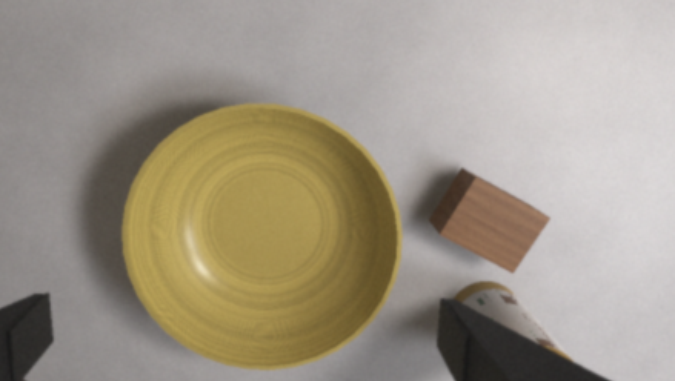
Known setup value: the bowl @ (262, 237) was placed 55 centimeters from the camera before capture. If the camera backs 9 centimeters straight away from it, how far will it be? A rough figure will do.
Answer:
64 centimeters
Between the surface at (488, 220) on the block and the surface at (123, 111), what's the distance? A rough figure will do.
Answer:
35 centimeters
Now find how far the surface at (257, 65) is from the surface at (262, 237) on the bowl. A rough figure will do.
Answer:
16 centimeters
